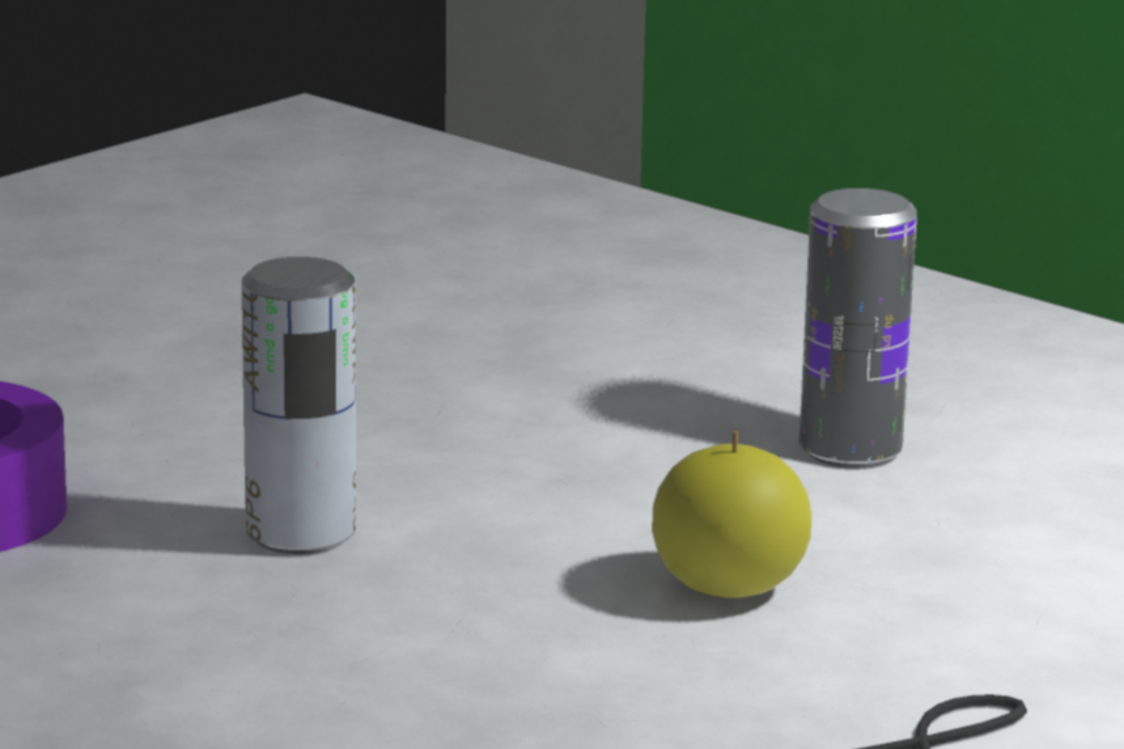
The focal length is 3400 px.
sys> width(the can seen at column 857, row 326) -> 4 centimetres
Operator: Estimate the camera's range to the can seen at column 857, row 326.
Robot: about 131 centimetres
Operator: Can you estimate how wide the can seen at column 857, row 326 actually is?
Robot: 4 centimetres
